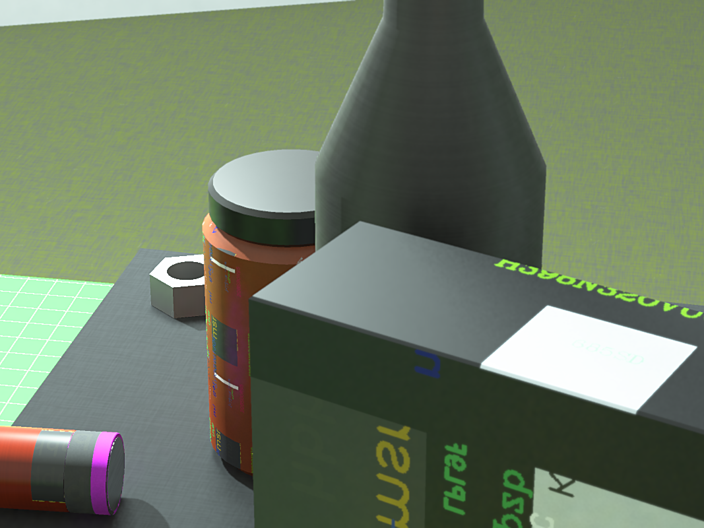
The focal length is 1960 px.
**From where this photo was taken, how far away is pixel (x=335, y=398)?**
Close to 539 mm.

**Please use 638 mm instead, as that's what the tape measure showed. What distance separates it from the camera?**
It's 638 mm away.

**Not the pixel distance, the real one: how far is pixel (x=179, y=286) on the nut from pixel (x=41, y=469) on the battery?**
Straight line: 211 mm.

